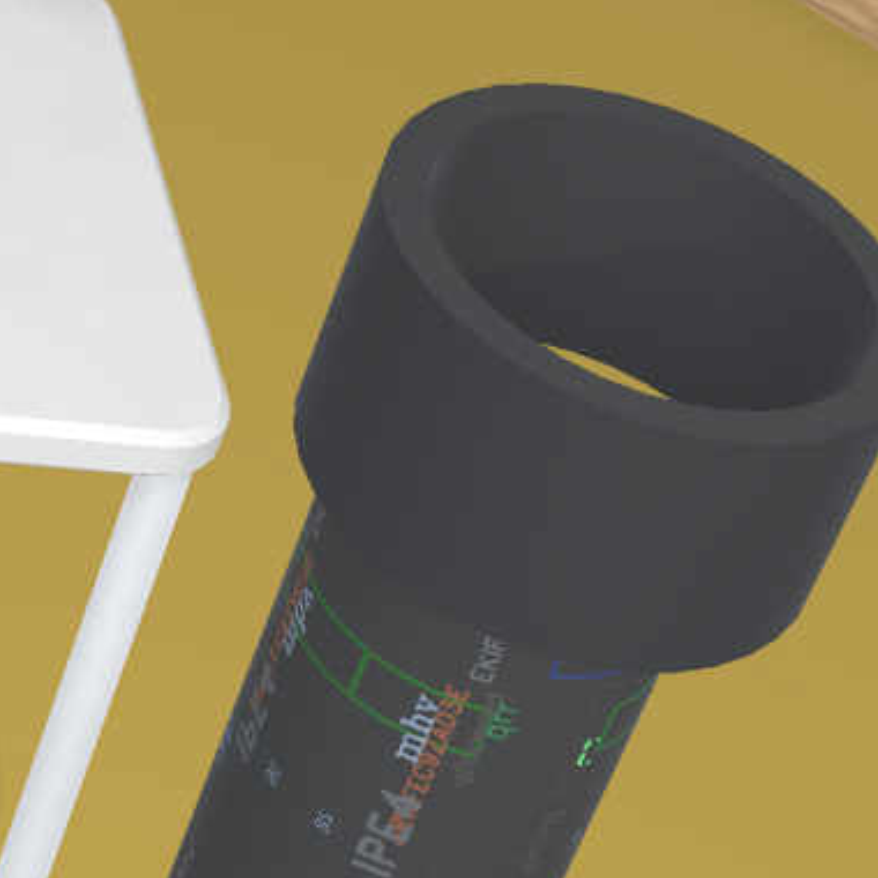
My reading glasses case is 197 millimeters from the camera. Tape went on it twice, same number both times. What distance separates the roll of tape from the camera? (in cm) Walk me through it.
True size ≈ 8.8 cm
Edge pixels: (338, 281), (864, 479)
Size in pixels = √((864 − 338)² + (479 − 281)²) = 562 px
Focal length ≈ 3870 px
Depth = focal length × true size / size in pixels = 3870 × 8.8 / 562 = 60.6 cm
